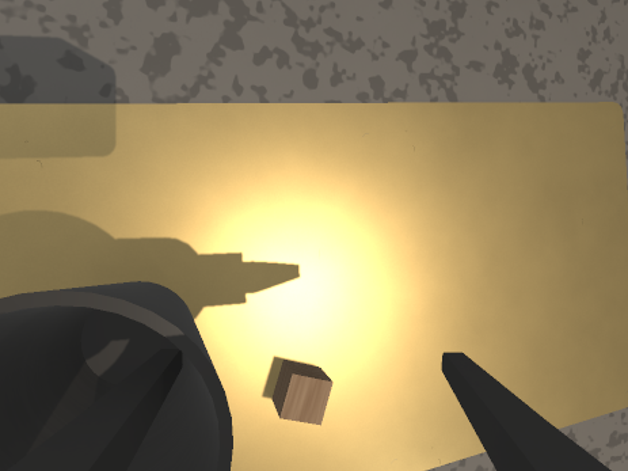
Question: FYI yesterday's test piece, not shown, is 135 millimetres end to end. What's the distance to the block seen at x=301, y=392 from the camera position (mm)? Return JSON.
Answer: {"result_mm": 170}

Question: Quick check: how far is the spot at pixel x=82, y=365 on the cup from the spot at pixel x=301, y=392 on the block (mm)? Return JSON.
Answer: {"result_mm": 94}

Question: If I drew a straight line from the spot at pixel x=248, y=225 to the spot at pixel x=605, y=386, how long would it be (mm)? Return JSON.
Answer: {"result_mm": 259}

